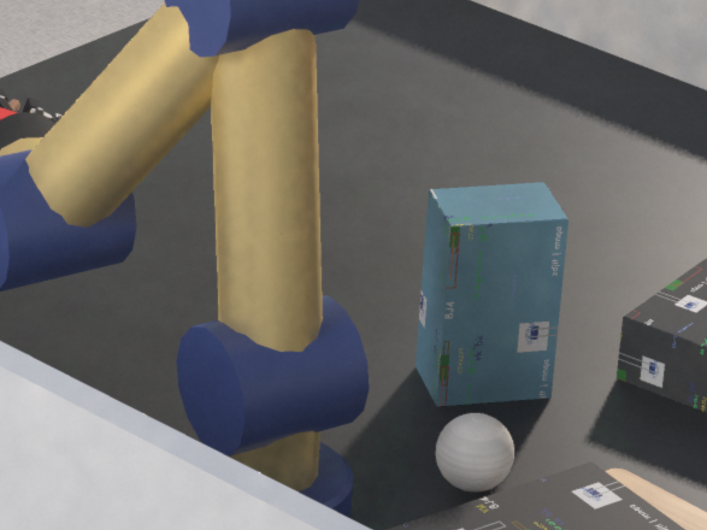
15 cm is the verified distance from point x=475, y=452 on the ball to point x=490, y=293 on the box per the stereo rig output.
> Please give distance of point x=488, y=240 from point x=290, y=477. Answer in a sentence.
The segment joining point x=488, y=240 and point x=290, y=477 has a length of 25 cm.
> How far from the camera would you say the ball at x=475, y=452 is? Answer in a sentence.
The camera sees the ball at x=475, y=452 at a depth of 236 cm.
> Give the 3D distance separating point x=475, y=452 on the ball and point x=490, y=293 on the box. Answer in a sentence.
The 3D distance between point x=475, y=452 on the ball and point x=490, y=293 on the box comes to 15 cm.
